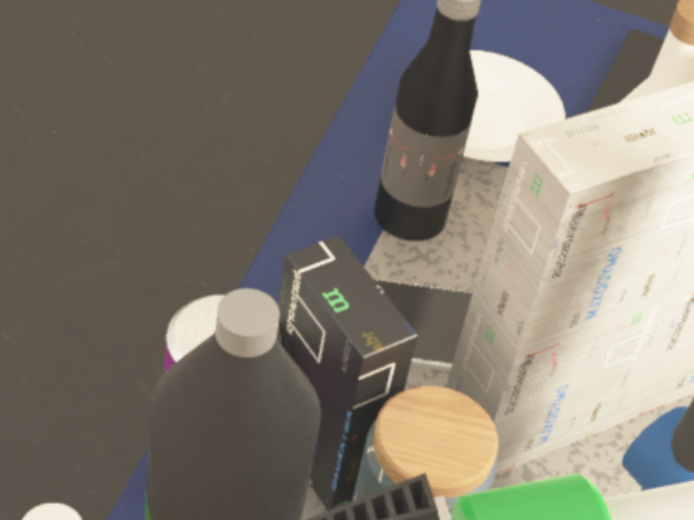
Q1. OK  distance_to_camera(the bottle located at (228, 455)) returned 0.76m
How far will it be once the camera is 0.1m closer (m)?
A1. 0.66m

